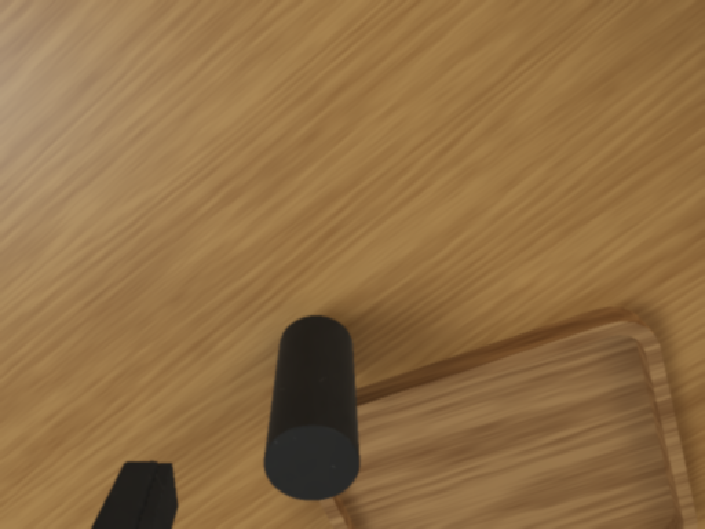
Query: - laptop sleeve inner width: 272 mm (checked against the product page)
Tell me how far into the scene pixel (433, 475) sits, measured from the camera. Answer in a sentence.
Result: The depth is 324 mm.
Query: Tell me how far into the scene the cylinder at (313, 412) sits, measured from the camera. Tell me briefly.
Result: Estimated at 225 mm.
